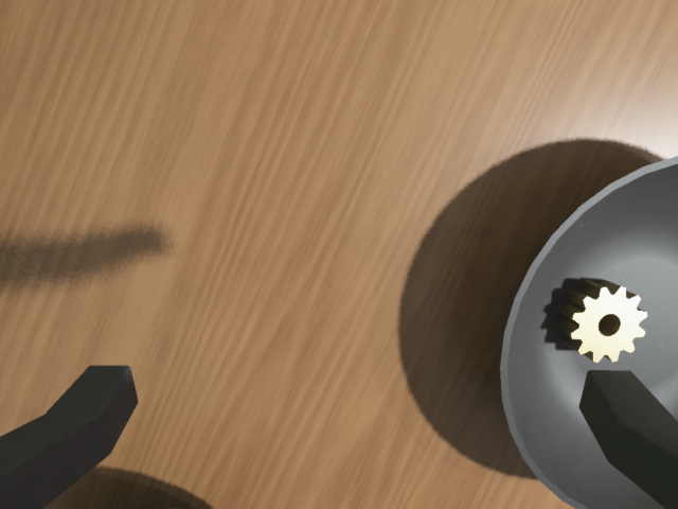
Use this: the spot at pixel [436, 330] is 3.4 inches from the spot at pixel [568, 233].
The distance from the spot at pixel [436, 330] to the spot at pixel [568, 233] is 3.4 inches.
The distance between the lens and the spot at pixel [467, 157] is 11 inches.
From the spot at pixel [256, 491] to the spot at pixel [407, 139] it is 8.5 inches.
